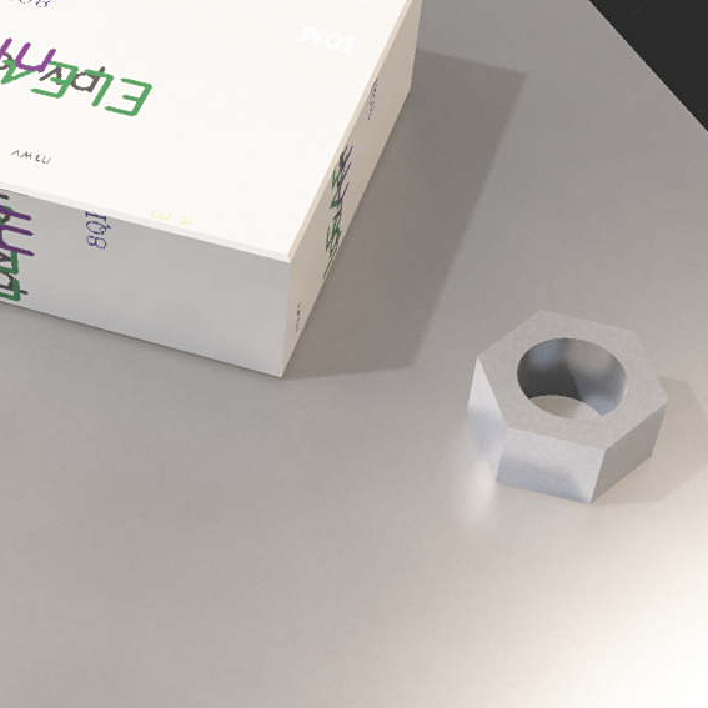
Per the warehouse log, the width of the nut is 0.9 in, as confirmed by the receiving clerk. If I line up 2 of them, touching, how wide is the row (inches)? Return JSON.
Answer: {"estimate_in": 1.8}
